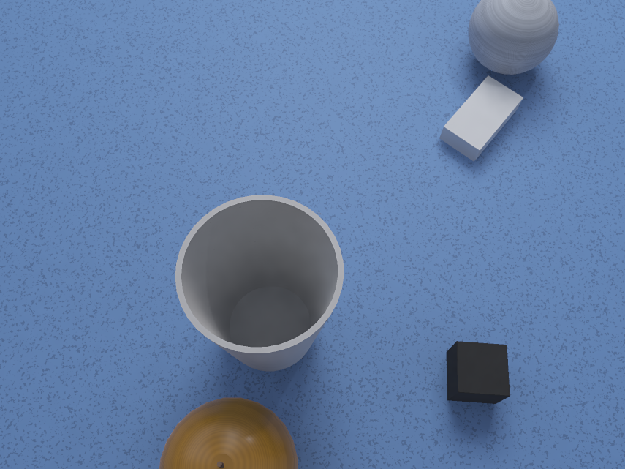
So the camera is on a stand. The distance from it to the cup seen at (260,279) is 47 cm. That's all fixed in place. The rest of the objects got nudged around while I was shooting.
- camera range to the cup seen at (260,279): 47 cm
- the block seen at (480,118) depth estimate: 53 cm
